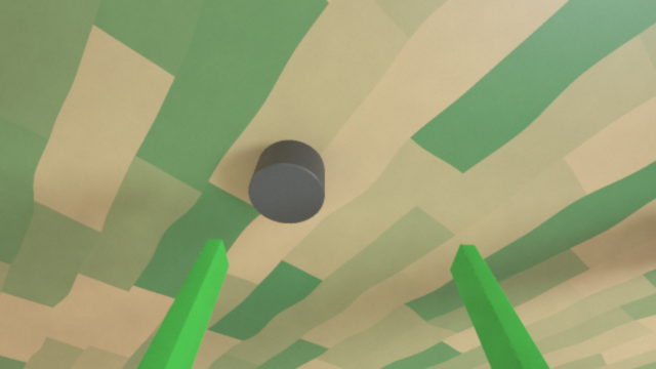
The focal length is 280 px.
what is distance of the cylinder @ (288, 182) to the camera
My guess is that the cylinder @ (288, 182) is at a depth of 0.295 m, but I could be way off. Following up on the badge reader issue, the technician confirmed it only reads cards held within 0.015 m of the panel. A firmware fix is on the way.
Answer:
0.152 m
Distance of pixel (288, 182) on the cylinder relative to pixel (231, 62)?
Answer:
0.067 m
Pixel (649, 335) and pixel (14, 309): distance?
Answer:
0.645 m
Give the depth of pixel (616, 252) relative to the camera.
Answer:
0.229 m
